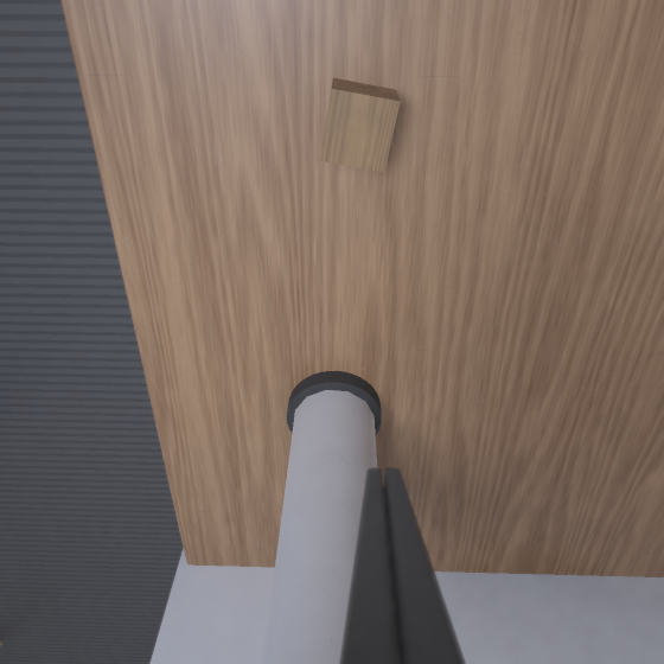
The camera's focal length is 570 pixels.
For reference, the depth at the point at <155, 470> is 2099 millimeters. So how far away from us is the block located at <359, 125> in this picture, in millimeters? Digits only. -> 494
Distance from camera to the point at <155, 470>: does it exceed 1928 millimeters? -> yep
